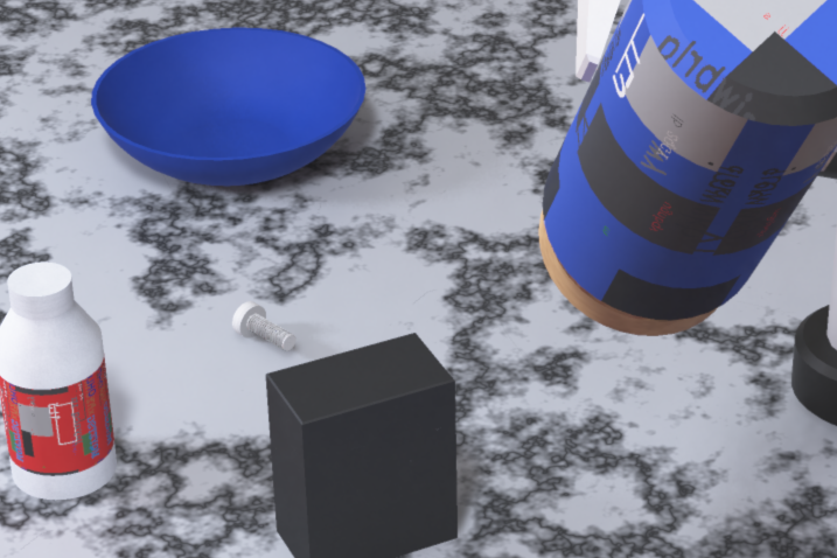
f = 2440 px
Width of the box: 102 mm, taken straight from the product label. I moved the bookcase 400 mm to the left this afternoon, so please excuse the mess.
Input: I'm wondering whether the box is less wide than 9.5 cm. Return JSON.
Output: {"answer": false}
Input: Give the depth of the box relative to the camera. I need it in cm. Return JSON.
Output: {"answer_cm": 127}
